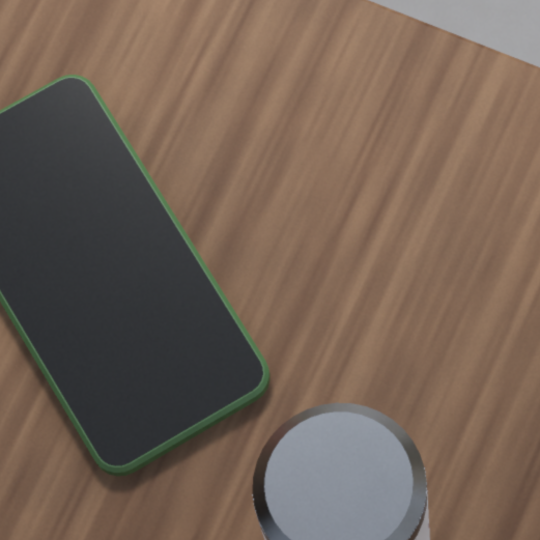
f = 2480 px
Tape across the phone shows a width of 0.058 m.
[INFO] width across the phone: 0.058 m
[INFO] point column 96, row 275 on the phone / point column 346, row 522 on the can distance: 0.165 m
